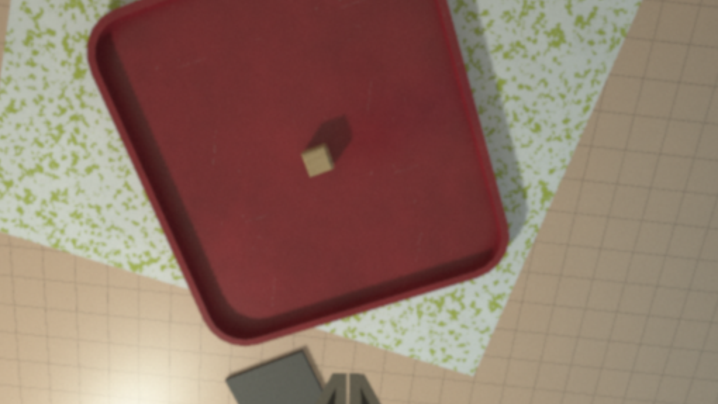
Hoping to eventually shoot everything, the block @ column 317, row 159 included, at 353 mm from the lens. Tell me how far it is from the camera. The block @ column 317, row 159 sits about 421 mm away.
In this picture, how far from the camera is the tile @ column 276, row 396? About 494 mm.
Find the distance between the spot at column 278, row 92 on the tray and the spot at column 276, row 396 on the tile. Roughly 290 mm in a straight line.
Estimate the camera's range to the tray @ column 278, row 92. 428 mm or so.
